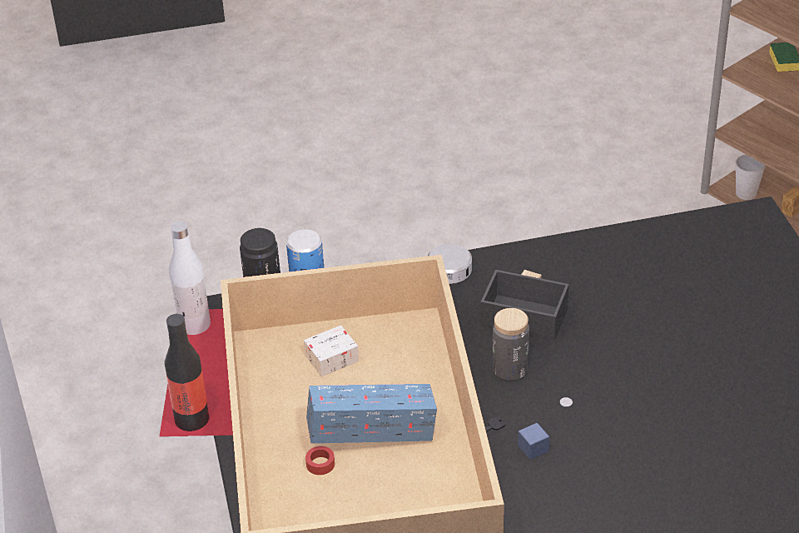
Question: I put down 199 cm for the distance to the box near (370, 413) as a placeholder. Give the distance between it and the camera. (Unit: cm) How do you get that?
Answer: Real span ≈ 9.4 cm
Opposite edges: (371, 385), (372, 441)
Span in the image = √((372 − 371)² + (441 − 385)²) = 56 px
Focal length ≈ 1580 px
Depth = focal length × real span / span in the image = 1580 × 9.4 / 56 = 265.2 cm
